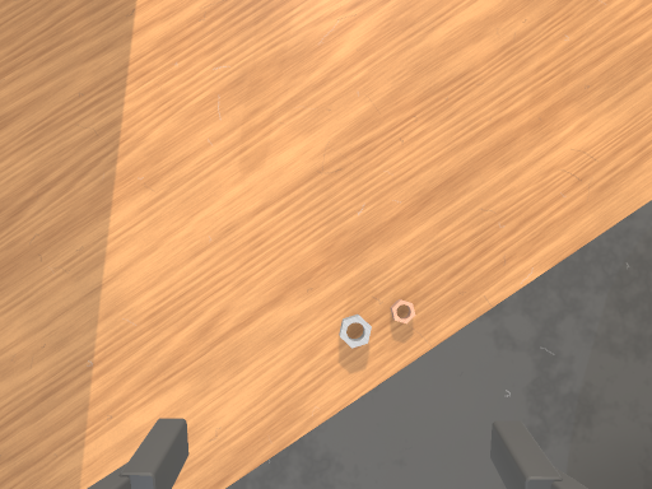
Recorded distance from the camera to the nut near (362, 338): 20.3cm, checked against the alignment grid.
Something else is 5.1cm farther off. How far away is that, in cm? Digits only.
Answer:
25.4
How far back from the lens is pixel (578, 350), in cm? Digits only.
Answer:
21.2
